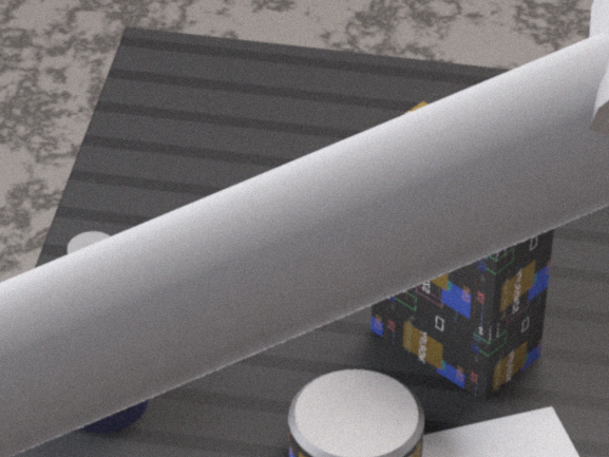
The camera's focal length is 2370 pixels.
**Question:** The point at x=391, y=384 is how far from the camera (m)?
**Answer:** 1.494 metres

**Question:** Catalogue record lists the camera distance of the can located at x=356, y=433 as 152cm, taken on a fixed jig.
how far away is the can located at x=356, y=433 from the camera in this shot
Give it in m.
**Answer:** 1.52 metres

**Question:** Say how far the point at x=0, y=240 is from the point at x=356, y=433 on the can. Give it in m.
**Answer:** 1.66 metres

